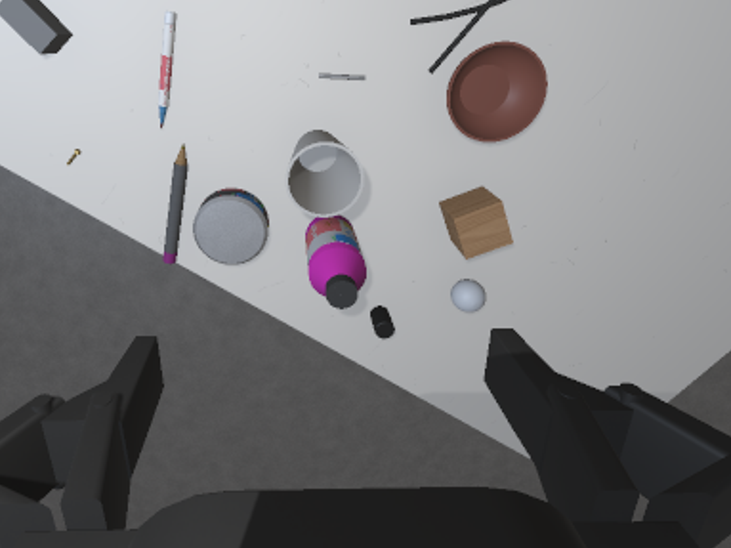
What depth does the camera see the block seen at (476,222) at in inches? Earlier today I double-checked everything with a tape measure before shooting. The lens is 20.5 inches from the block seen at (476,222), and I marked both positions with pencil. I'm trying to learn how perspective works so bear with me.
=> The camera is 20.5 inches from the block seen at (476,222).
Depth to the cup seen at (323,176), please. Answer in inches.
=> The camera is 19.7 inches from the cup seen at (323,176).
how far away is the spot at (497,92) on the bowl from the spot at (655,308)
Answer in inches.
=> I get 14.2 inches.
